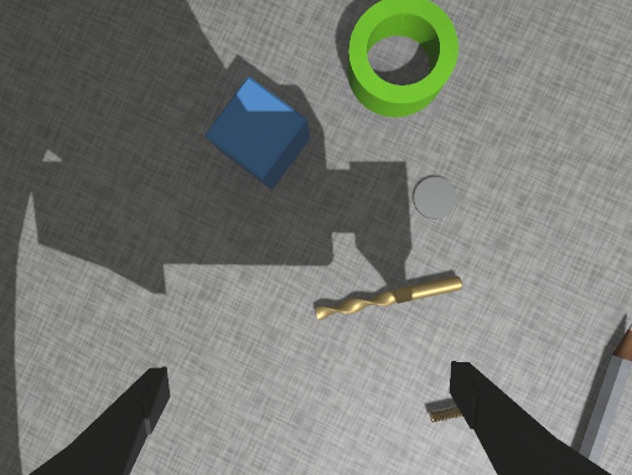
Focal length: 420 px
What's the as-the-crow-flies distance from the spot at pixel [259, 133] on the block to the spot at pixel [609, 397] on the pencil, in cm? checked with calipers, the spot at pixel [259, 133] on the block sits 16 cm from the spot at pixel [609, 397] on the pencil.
16 cm
